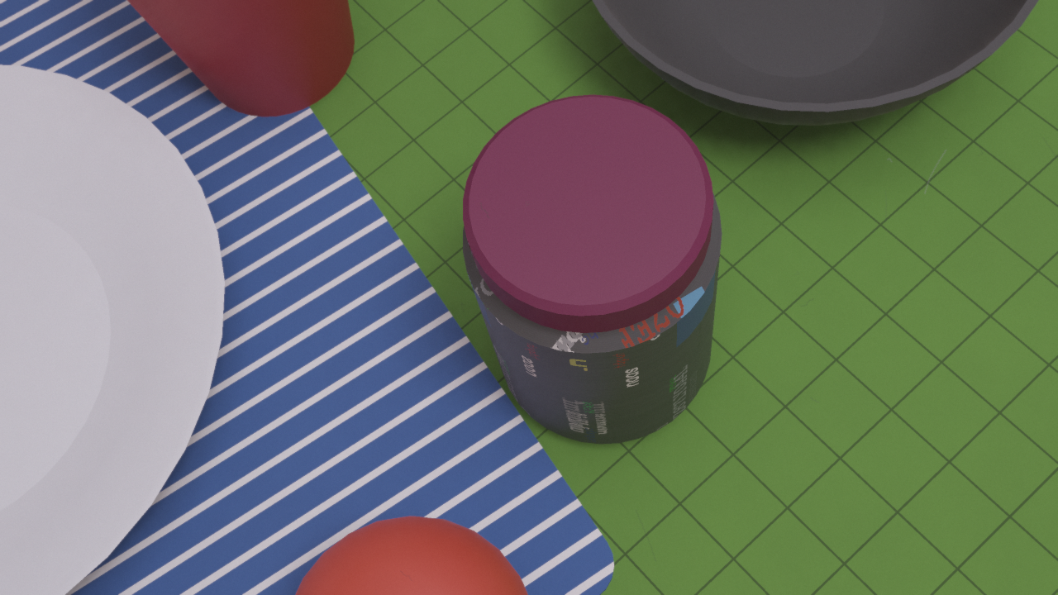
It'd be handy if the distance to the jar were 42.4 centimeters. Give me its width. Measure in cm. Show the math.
Depth ≈ 31.8 cm
Edge pixels: (466, 268), (718, 268)
Apparent size = 718 - 466 = 252 px
Focal length ≈ 1200 px
Physical size = depth × apparent size / focal length = 31.8 × 252 / 1200 = 6.7 cm
